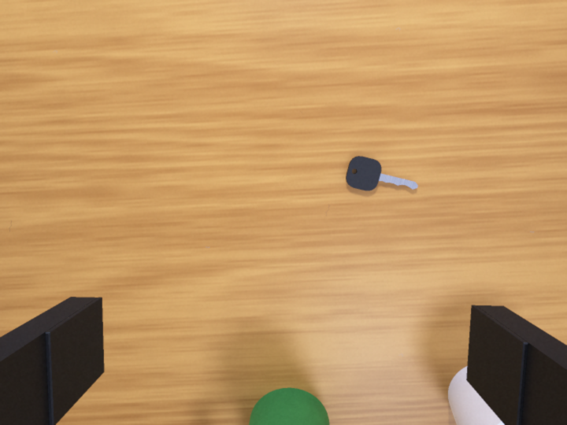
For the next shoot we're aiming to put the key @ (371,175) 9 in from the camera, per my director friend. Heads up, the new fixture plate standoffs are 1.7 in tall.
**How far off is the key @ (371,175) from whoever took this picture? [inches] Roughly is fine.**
12 in.

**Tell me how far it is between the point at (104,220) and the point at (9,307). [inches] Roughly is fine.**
4 in.

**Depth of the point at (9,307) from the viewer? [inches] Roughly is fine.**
13 in.

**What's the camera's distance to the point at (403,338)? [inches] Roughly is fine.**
13 in.

